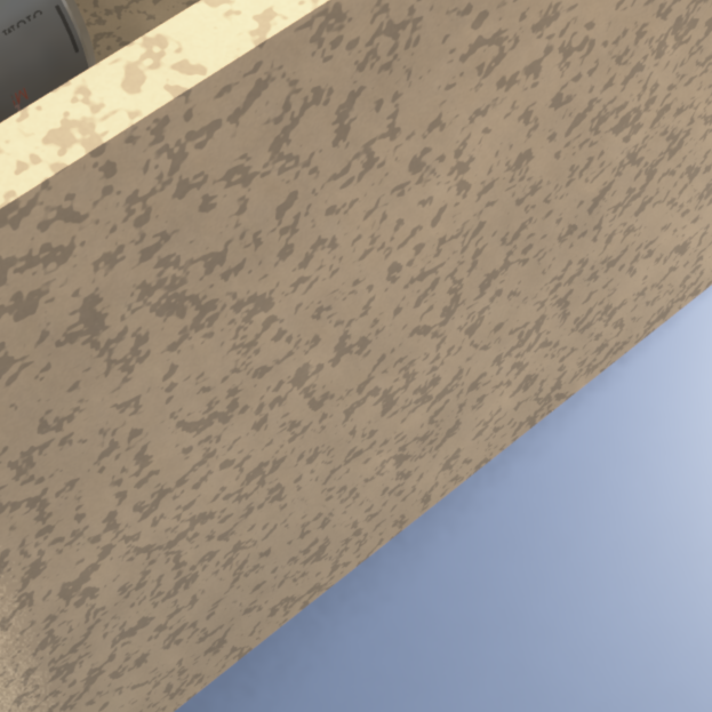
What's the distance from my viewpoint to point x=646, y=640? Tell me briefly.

Point x=646, y=640 sits about 41 cm away.

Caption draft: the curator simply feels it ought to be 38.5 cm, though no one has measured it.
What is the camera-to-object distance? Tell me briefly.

About 41 cm.

